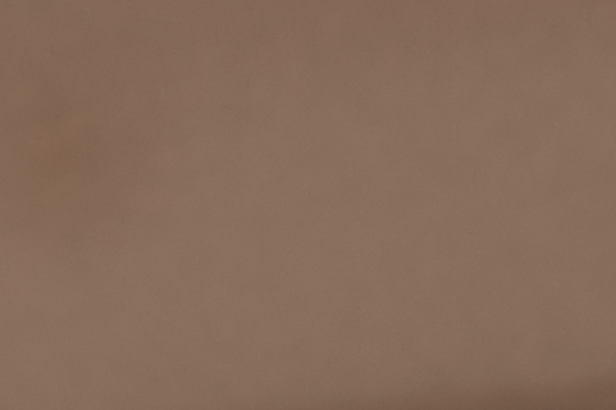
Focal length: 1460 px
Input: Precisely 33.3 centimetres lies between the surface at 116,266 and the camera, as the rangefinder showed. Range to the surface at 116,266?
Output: 33.3 centimetres
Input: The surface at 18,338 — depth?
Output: approximately 35 centimetres
